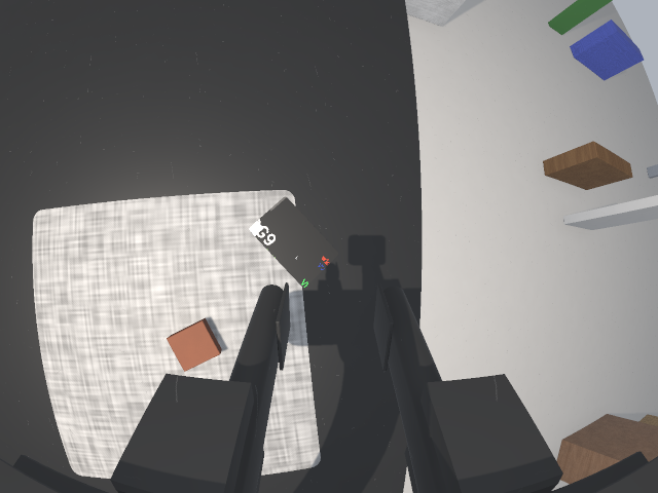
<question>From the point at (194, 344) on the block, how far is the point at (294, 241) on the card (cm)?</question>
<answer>14.7 cm</answer>
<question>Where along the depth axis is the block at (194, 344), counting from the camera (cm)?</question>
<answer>It's roughly 28.6 cm from the lens.</answer>
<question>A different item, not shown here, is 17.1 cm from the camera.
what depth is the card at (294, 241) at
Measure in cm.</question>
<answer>Roughly 34.5 cm from the viewpoint.</answer>
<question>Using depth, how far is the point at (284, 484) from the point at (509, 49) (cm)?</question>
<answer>Looks like 210.3 cm.</answer>
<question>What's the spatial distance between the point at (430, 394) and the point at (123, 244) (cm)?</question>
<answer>About 33.8 cm, straight-line.</answer>
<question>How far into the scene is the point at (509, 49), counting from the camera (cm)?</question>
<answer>144.3 cm.</answer>
